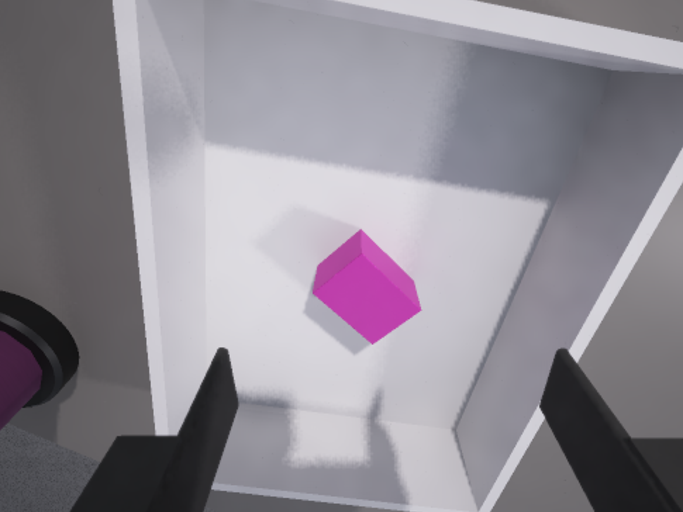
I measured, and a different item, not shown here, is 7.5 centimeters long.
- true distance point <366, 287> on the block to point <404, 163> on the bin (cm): 6.9
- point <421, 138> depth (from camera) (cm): 19.2
